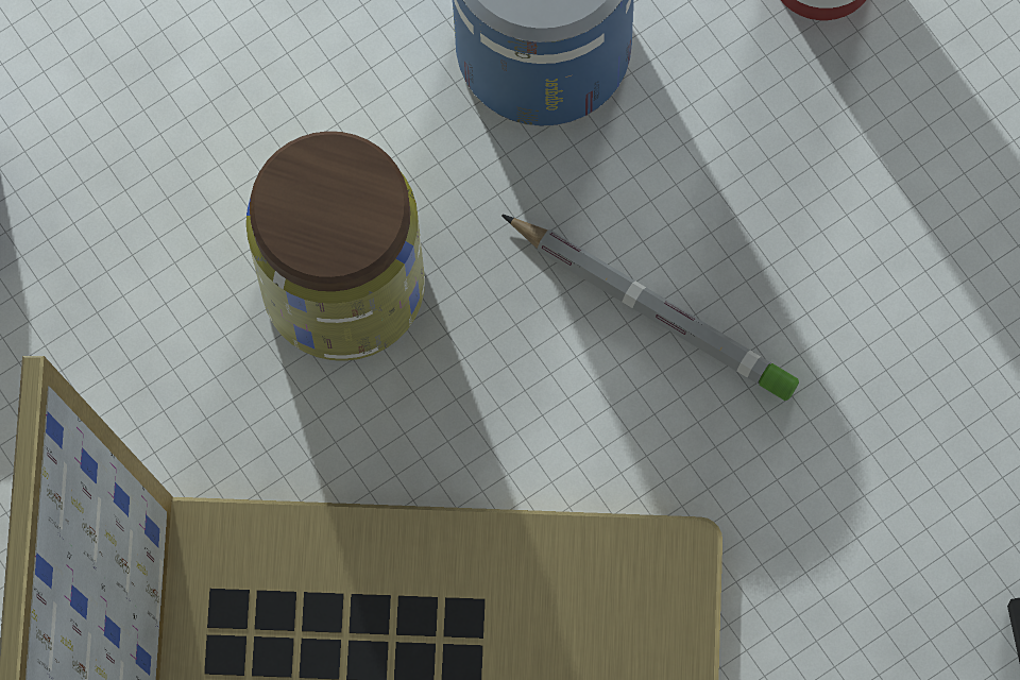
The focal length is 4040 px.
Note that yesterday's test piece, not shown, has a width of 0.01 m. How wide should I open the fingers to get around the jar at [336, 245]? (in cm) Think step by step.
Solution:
Depth ~ 158.4 cm
Edges: (251, 256), (419, 235)
Size in pixels = sqrt((419 - 251)**2 + (256 - 235)**2) = 169 px
True size = depth * size in pixels / focal length = 158.4 * 169 / 4040 = 6.6 cm
